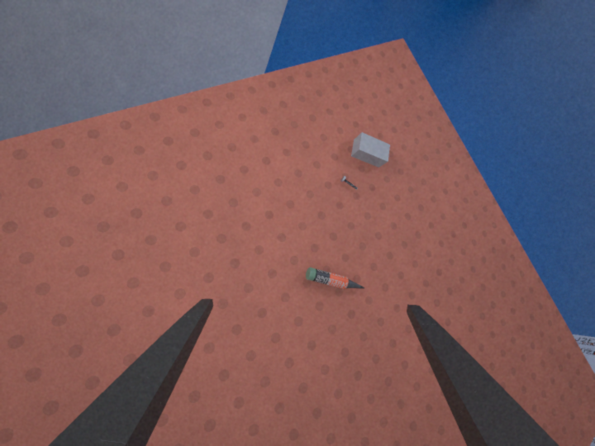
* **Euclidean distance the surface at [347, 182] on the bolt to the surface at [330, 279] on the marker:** 14.7 centimeters
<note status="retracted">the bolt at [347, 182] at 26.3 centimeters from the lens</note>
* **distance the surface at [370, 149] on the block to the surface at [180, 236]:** 29.3 centimeters
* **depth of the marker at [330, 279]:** 35.2 centimeters
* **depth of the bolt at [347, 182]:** 40.5 centimeters
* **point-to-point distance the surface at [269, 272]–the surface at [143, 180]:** 18.4 centimeters
